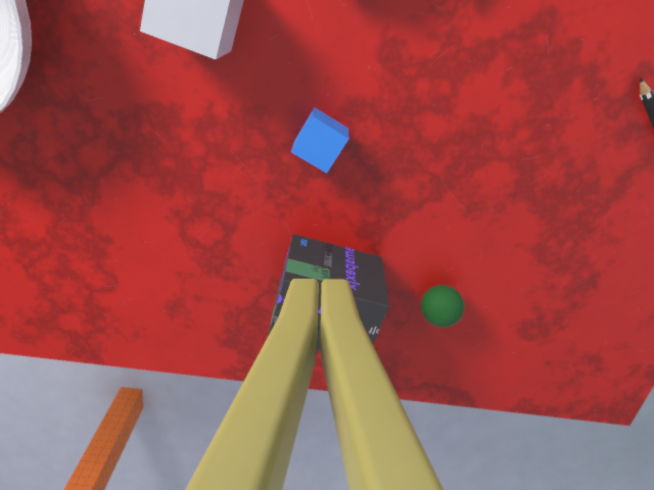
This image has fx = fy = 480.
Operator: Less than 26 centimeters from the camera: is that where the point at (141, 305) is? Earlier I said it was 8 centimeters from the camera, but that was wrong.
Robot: no
